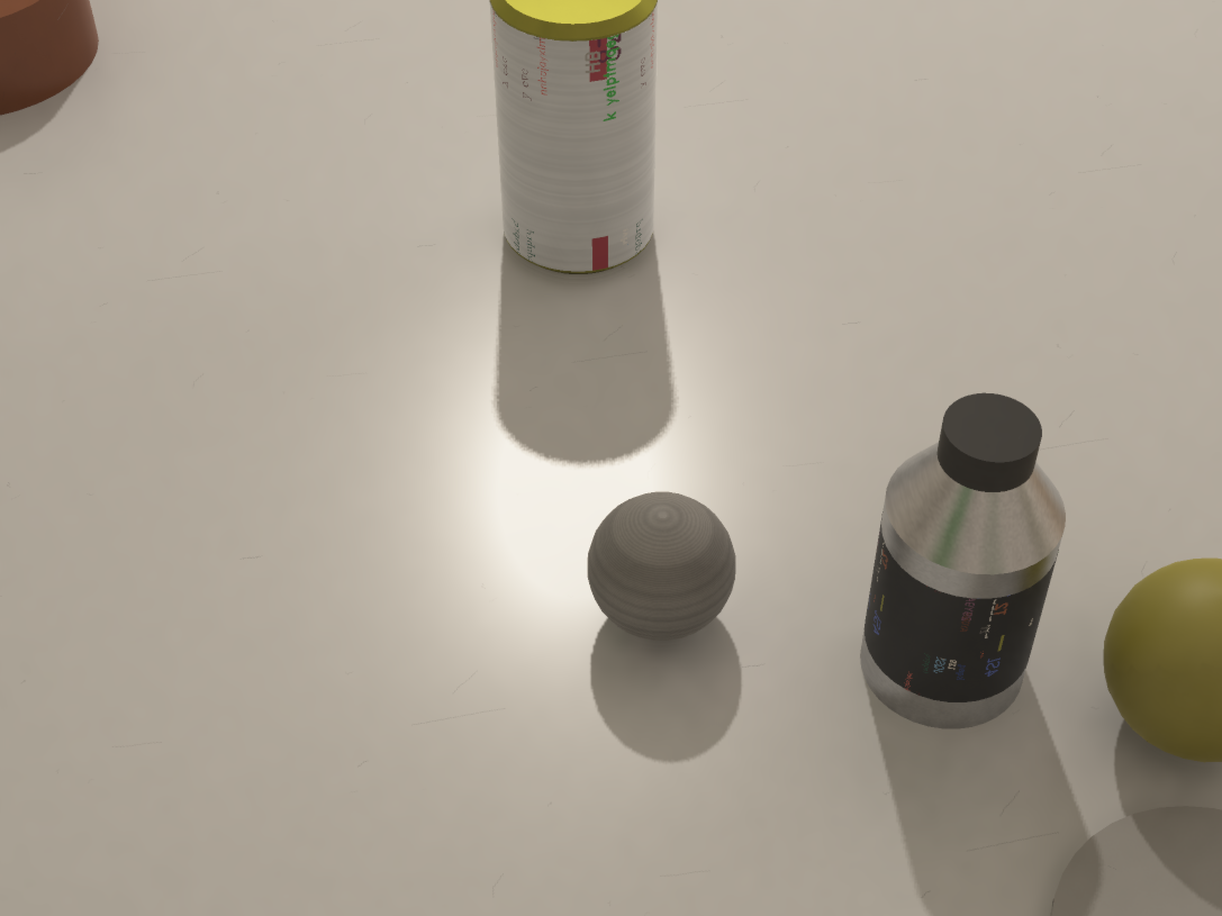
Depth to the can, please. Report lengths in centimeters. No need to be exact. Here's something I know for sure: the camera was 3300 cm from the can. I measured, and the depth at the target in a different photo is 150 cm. That 3300 cm doesn't fit this picture. I'd estimate 70 cm.
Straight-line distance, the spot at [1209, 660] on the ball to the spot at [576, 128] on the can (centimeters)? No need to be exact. 32 cm
